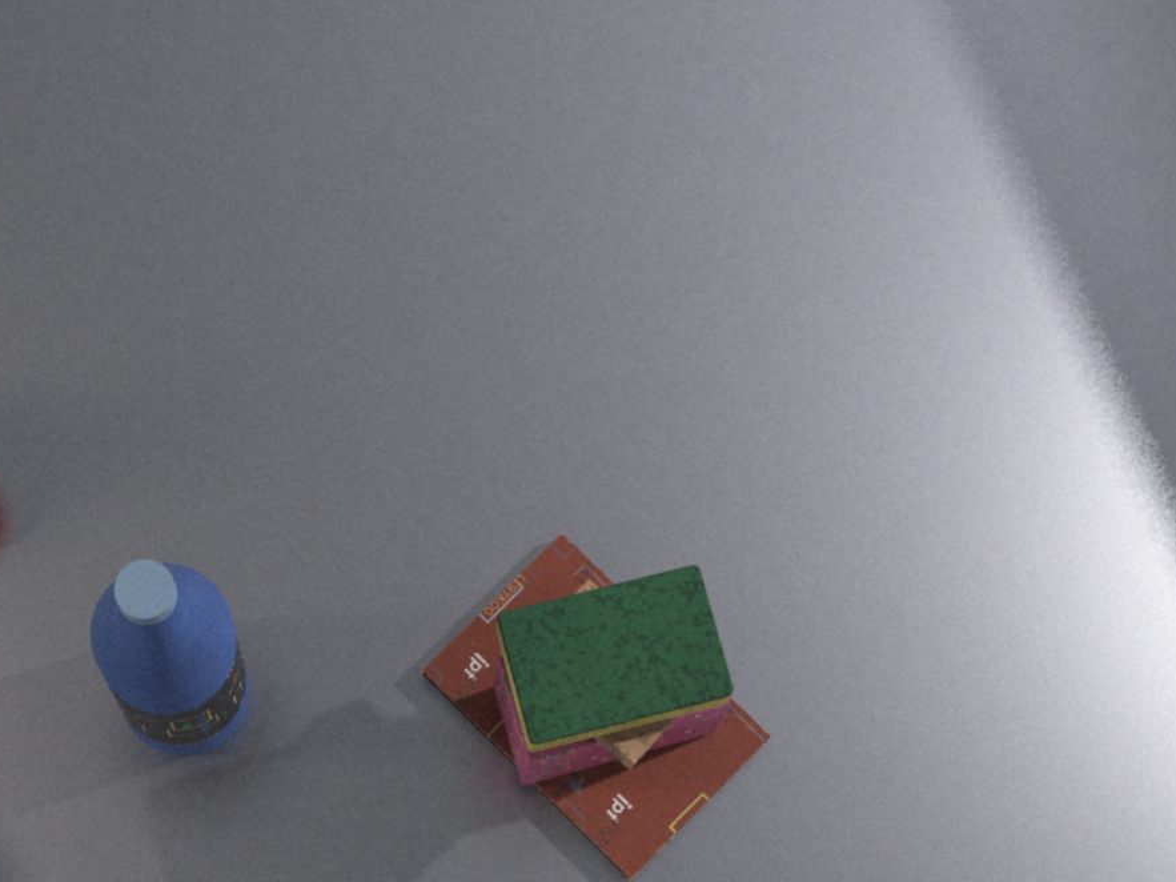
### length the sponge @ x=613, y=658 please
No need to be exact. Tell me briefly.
The span of the sponge @ x=613, y=658 along its longest direction is 11cm.

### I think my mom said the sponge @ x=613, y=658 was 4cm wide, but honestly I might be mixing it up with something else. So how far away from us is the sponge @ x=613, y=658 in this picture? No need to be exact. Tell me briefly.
The depth of the sponge @ x=613, y=658 is 164cm.

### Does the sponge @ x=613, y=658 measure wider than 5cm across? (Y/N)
Y

